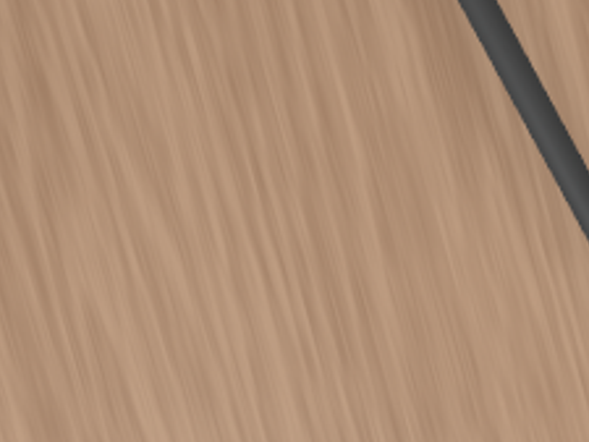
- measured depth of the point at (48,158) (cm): 15
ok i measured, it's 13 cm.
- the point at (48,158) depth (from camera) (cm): 13
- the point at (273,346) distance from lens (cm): 12
